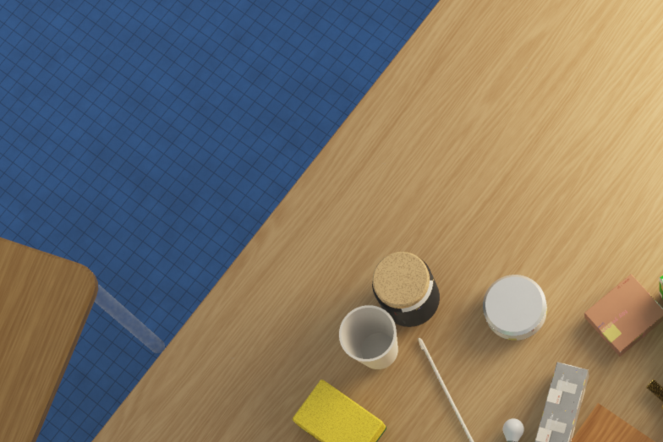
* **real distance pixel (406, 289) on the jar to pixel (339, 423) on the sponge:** 0.2 m.
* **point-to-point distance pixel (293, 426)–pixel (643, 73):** 0.69 m.
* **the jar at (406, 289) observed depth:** 2.26 m.
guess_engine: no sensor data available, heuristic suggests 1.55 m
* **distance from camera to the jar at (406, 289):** 2.26 m.
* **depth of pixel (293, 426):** 2.34 m.
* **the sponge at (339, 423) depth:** 2.29 m.
